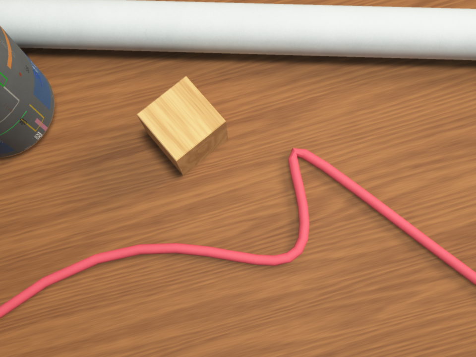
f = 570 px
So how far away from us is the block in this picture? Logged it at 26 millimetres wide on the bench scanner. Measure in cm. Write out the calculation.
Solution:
Actual size = 2.6 cm, as given
Edge pixels: (158, 146), (210, 104)
Apparent size = sqrt((210 - 158)**2 + (146 - 104)**2) = 67 px
Depth = focal length * actual size / apparent size = 570 * 2.6 / 67 = 22.1 cm
